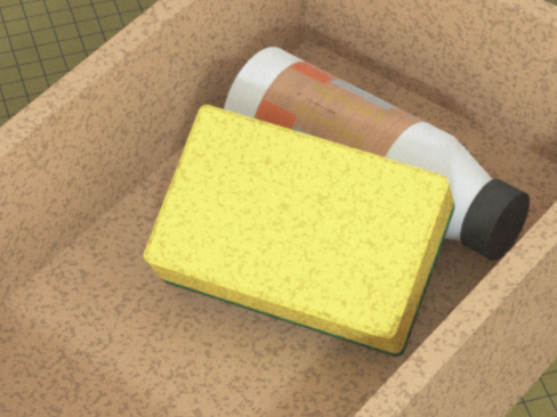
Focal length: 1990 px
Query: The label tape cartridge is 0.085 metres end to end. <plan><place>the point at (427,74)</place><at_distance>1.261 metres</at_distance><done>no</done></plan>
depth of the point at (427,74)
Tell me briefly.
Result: 0.854 metres, roughly.
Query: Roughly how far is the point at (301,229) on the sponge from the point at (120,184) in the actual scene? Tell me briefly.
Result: About 0.107 metres, straight-line.
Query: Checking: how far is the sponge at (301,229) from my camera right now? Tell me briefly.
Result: Somewhere near 0.745 metres.
